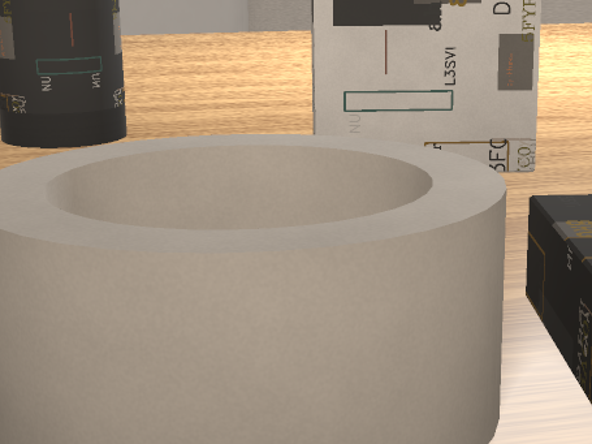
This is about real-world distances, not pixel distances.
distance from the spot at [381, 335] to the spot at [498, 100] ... 0.28 m.
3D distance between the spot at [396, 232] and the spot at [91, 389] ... 0.057 m.
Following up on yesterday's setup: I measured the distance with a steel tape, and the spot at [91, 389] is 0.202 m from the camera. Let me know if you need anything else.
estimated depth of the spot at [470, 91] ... 0.464 m.
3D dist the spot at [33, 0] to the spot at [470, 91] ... 0.19 m.
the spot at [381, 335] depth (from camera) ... 0.2 m.
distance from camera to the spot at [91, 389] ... 0.202 m.
